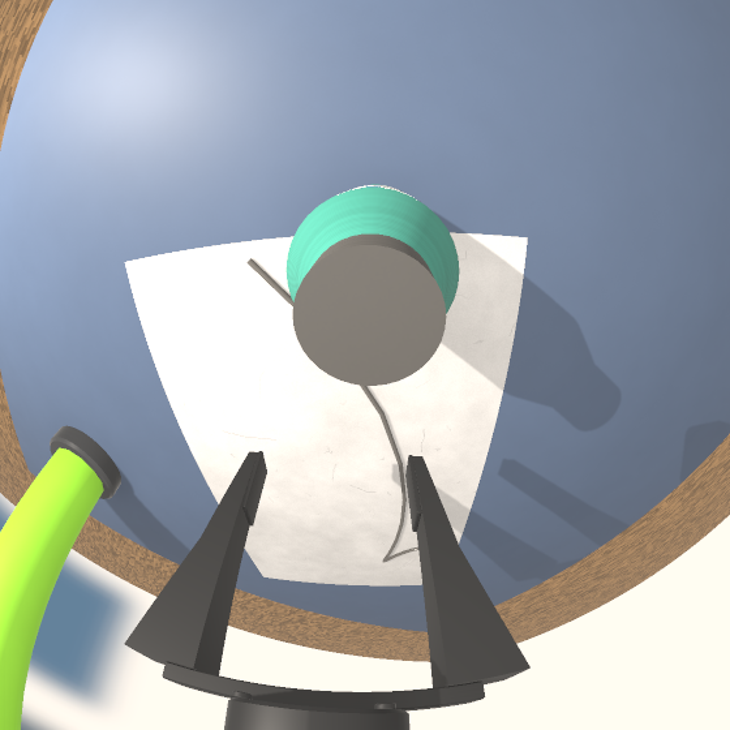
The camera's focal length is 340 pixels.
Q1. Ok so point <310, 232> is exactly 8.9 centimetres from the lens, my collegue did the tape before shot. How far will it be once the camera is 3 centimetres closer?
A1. 5.9 centimetres

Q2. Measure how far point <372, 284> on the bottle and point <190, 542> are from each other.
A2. 45.9 centimetres

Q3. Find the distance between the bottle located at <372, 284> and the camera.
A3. 6.8 centimetres

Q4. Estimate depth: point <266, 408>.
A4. 23.7 centimetres

